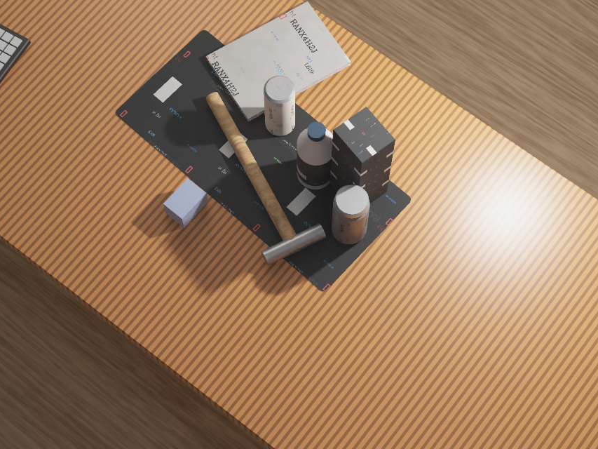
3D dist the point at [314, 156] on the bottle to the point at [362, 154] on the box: 12 cm
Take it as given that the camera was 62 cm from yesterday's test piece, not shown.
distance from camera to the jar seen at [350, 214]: 211 cm
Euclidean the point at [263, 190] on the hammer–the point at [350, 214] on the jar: 20 cm
